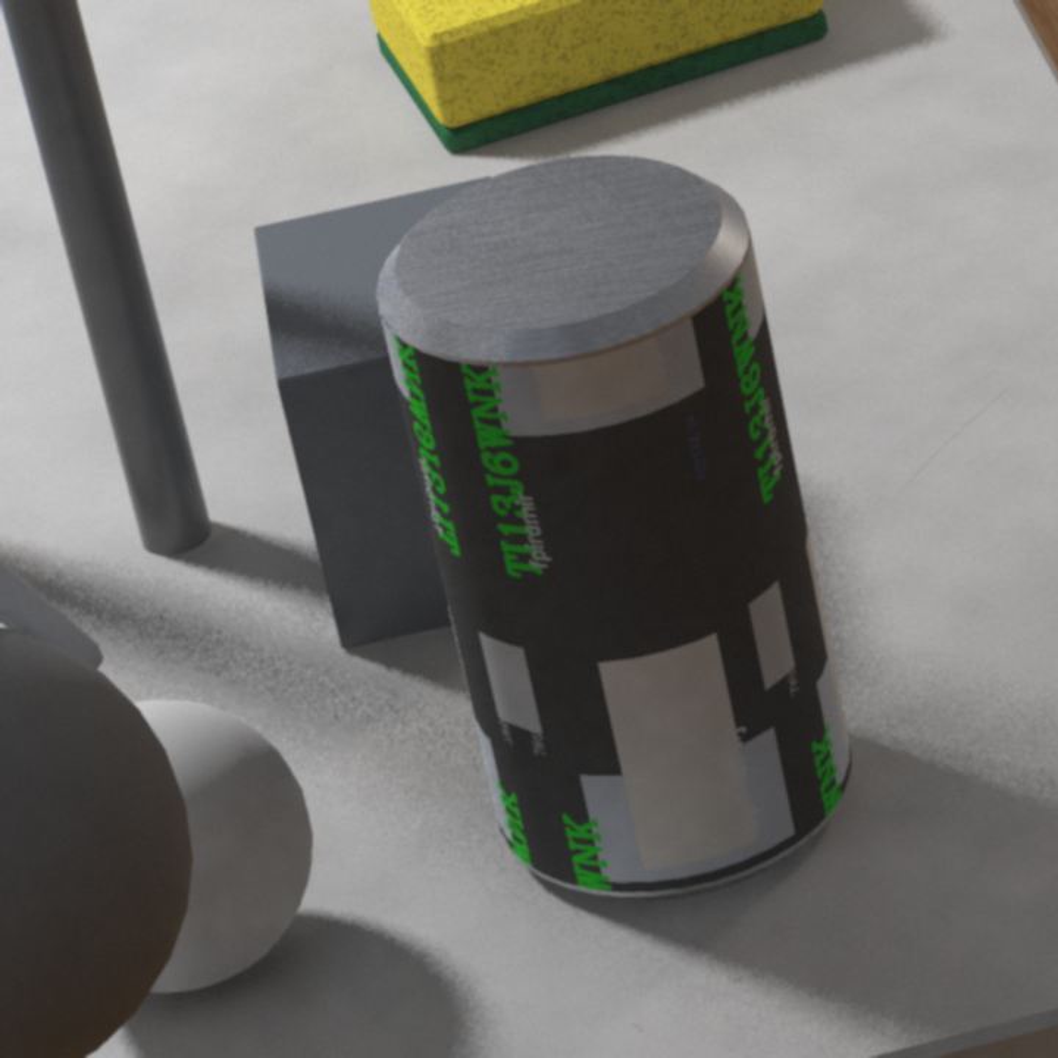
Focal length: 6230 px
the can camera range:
107.6 cm
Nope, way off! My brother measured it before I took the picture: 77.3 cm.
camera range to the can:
77.3 cm
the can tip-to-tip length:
9.6 cm
